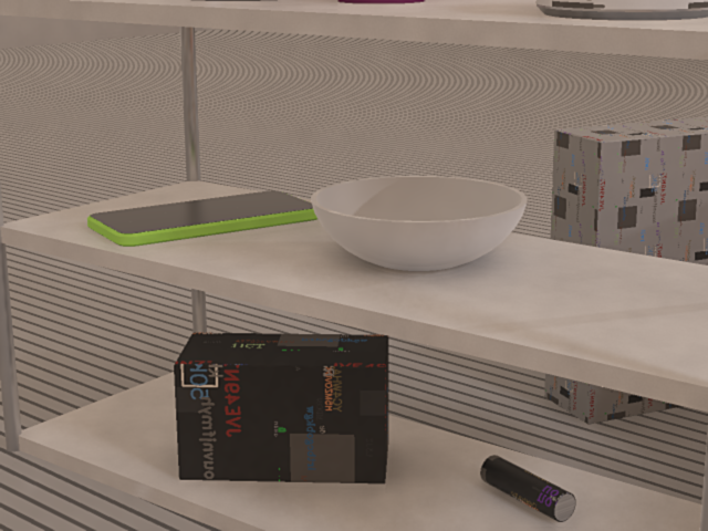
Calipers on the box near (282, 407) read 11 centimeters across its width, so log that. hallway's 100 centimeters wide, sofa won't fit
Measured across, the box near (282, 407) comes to 11 centimeters.
